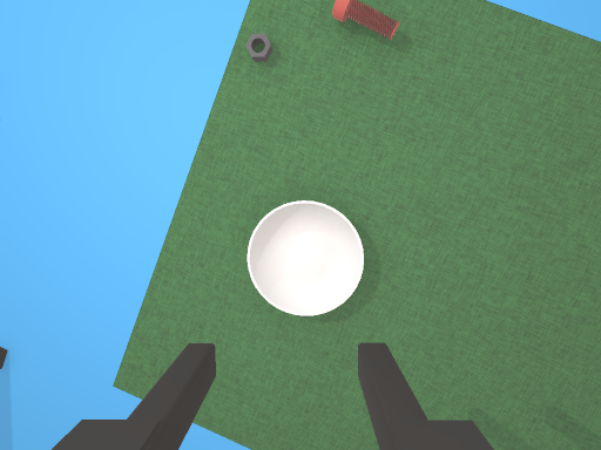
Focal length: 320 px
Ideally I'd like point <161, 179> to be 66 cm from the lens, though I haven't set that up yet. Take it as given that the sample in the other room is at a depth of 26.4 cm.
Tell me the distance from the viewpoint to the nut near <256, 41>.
37.4 cm
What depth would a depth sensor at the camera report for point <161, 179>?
111 cm
